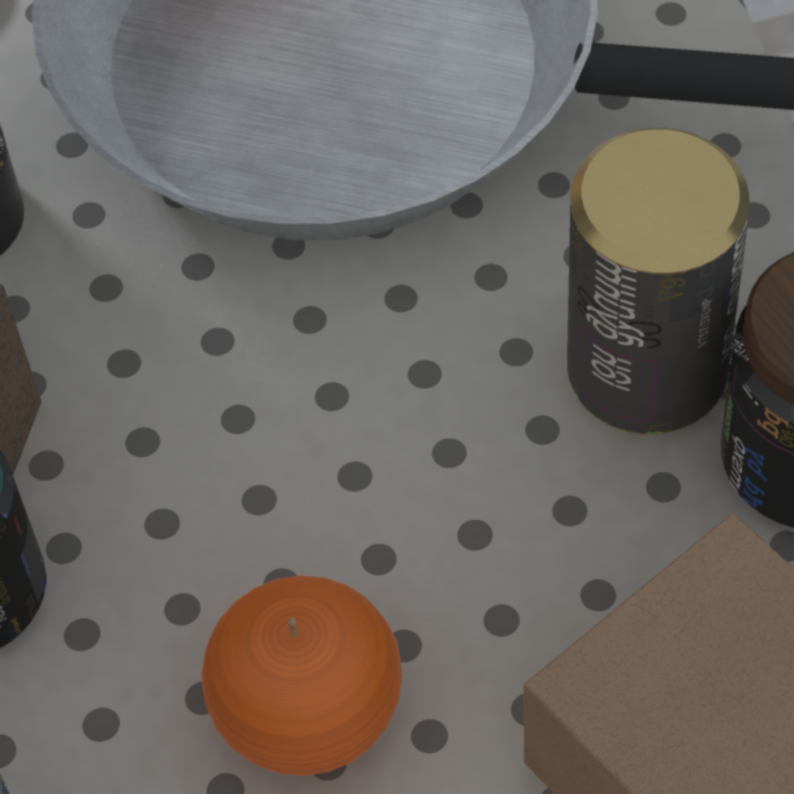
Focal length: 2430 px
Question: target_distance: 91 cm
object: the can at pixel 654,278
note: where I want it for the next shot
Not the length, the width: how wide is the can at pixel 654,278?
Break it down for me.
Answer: Depth ≈ 91.2 cm
Endpoints: (569, 279), (739, 282)
Size in the image = √((739 − 569)² + (282 − 279)²) = 170 px
Physical size = depth × size in the image / focal length = 91.2 × 170 / 2430 = 6.4 cm
